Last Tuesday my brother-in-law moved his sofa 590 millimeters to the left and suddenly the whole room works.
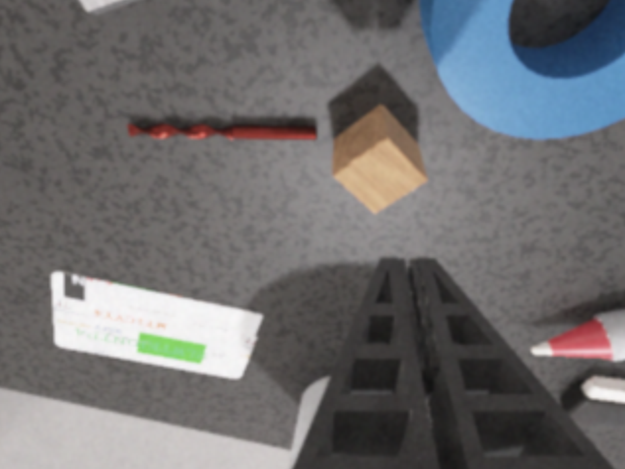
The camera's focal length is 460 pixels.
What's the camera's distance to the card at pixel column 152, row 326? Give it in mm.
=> Approximately 211 millimeters.
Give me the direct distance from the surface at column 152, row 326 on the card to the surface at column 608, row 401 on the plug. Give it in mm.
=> Approximately 217 millimeters.
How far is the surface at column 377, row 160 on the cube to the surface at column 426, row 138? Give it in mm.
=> Approximately 26 millimeters.
